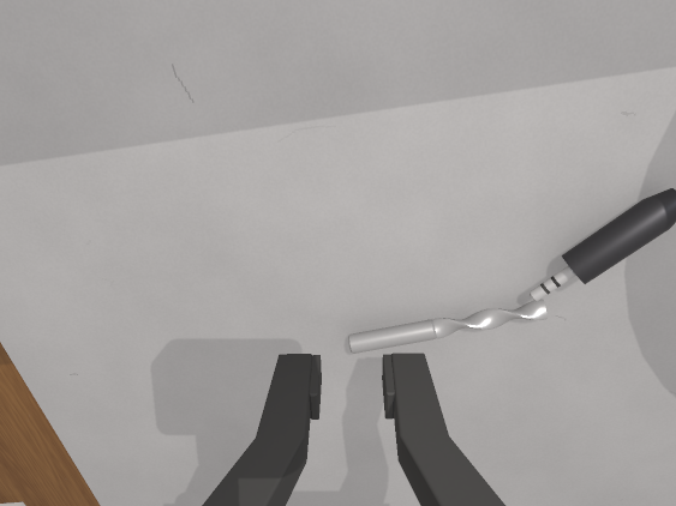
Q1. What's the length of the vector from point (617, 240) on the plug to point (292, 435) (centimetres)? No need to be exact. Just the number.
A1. 10

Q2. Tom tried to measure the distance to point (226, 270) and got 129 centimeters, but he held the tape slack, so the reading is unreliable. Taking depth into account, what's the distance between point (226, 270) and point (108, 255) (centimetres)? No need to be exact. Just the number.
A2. 4

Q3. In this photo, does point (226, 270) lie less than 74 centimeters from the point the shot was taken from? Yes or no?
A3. yes

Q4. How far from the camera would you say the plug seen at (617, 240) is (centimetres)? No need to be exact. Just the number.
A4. 13

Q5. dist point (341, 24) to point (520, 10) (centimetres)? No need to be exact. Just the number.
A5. 4

